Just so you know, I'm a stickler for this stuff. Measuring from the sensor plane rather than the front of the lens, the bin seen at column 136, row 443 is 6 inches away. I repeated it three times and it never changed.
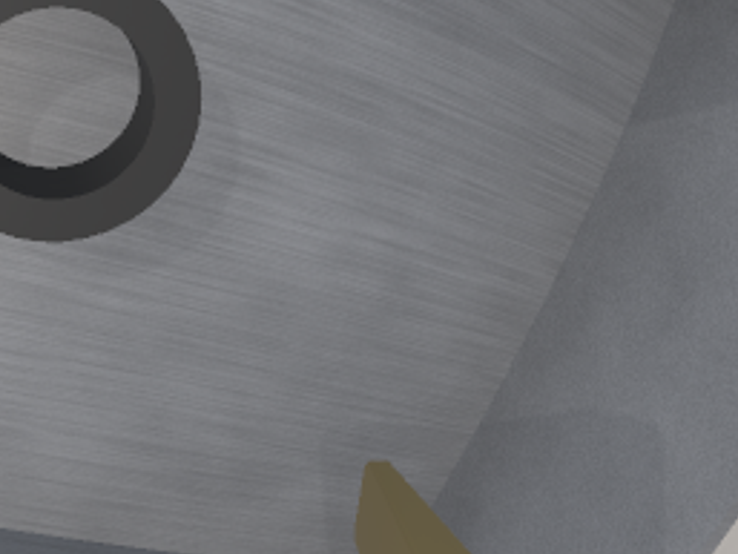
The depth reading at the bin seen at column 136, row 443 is 6 inches.
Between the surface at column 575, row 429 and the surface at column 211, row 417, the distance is 3 inches.
